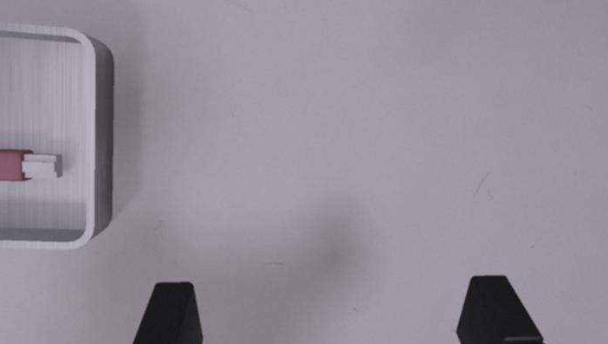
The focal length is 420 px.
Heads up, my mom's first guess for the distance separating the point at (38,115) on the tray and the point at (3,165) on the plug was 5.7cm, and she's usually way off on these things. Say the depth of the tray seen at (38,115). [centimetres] 21.8cm
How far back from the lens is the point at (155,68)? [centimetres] 22.3cm
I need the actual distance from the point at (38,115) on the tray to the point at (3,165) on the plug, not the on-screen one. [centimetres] 3cm
